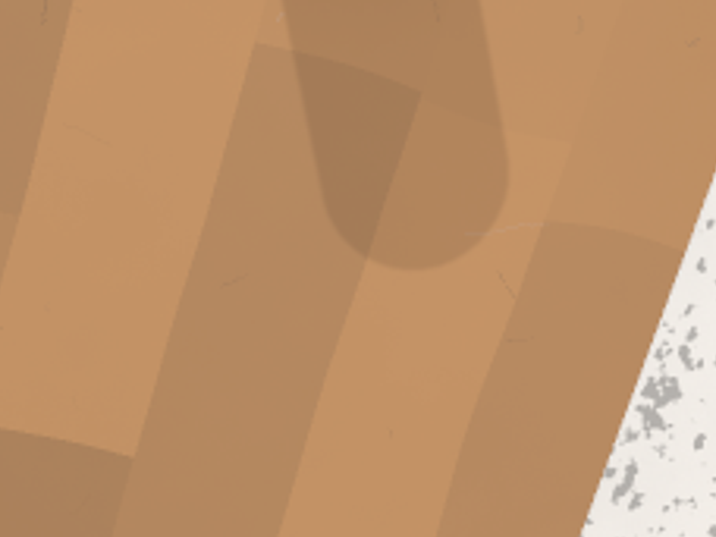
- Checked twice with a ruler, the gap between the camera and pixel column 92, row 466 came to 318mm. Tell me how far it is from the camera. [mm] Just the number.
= 318
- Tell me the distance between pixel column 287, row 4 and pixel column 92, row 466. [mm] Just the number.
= 111
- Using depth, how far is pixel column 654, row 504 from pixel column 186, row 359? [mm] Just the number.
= 120
